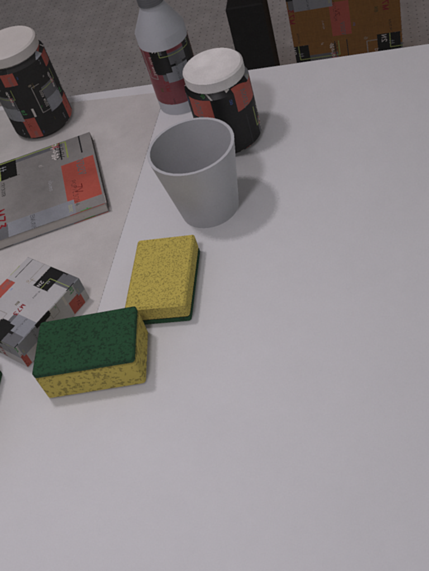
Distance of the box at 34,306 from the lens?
72.3 cm
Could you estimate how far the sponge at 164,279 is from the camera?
71.6 cm
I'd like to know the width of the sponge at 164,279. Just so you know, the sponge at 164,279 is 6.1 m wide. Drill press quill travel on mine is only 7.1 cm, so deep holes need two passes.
Roughly 6.1 cm. The 6.1 m figure must have the wrong number or unit.
